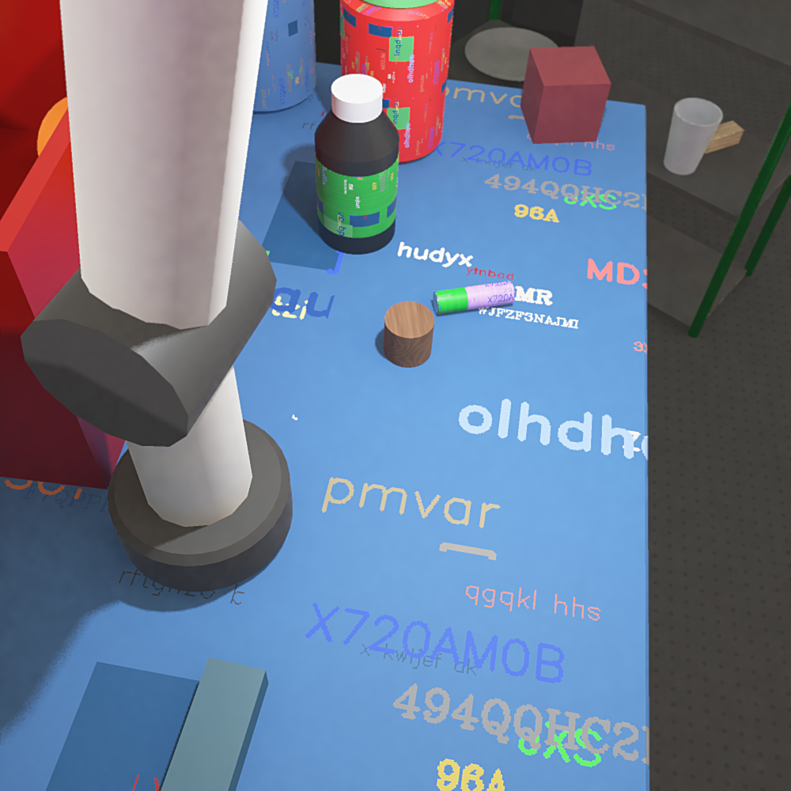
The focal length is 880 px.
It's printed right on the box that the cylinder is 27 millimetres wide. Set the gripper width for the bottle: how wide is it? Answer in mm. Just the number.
49
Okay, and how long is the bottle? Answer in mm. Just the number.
109
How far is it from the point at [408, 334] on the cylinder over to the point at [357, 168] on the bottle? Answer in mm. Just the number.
104
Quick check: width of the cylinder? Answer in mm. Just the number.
27
